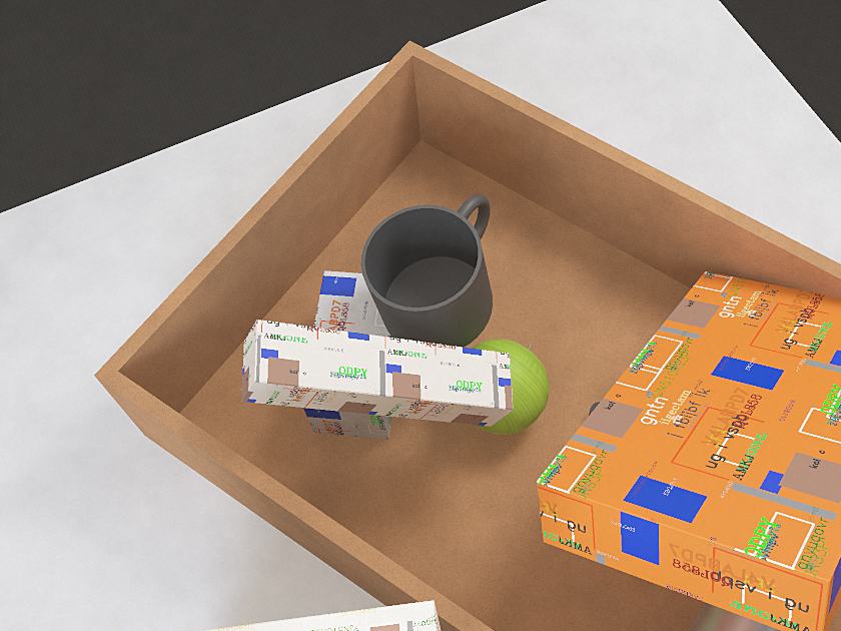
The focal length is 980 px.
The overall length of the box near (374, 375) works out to 194 mm.
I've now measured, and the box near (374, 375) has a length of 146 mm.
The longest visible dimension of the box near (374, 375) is 146 mm.
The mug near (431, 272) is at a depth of 610 mm.
